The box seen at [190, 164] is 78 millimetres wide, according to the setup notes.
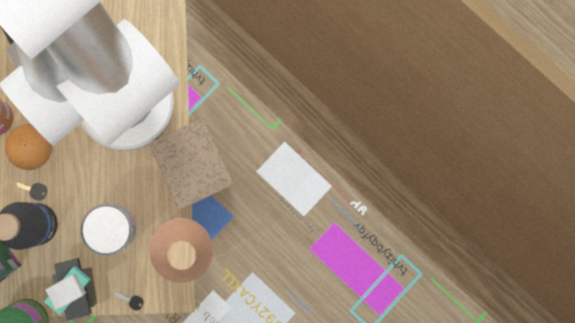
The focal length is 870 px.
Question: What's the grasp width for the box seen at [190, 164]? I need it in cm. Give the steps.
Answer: Physical span ≈ 7.8 cm (from the question)
No estimate is needed, so the answer is 7.8 cm.
